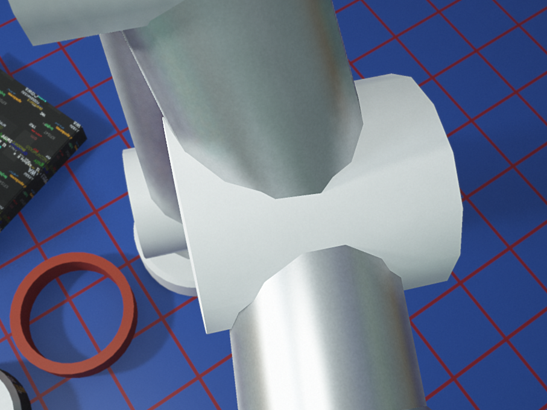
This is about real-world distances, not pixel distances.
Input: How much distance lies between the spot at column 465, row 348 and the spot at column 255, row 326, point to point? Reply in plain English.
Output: A string stretched from the spot at column 465, row 348 to the spot at column 255, row 326 would measure 13.9 inches.
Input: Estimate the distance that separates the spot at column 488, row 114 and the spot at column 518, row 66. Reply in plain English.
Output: Going straight from the spot at column 488, row 114 to the spot at column 518, row 66 covers 2.4 inches.
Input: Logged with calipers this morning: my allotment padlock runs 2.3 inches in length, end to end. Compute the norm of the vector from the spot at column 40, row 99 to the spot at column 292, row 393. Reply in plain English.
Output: The distance from the spot at column 40, row 99 to the spot at column 292, row 393 is 16.9 inches.
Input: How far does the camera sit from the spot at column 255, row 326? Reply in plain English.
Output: The distance between the lens and the spot at column 255, row 326 is 7.3 inches.
